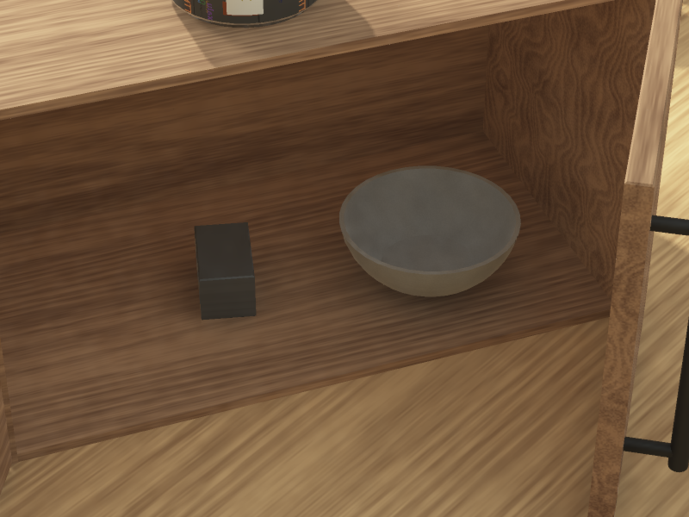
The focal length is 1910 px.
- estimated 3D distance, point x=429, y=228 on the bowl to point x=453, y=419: 166 mm.
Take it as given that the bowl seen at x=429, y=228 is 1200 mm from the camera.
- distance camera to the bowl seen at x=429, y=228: 1200 mm.
